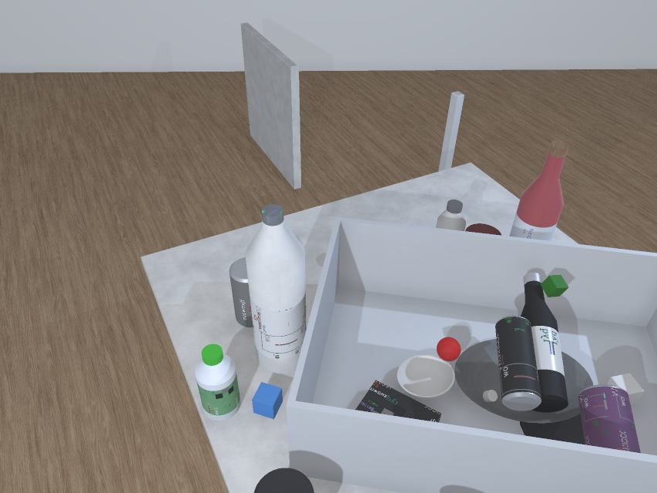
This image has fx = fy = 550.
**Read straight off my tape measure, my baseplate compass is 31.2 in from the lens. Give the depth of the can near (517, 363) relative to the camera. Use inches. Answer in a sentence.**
The z-distance from the camera to the can near (517, 363) is 30.9 in.

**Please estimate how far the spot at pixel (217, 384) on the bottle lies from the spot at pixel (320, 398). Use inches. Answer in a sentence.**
A straight line from the spot at pixel (217, 384) on the bottle to the spot at pixel (320, 398) would be 7.1 in long.

